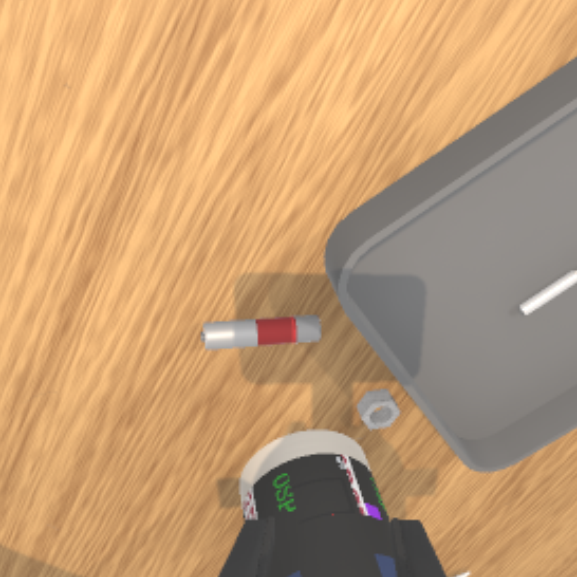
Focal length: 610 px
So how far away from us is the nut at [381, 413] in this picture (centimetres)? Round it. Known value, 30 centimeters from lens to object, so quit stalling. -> 30 centimeters
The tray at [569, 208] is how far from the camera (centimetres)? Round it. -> 26 centimeters
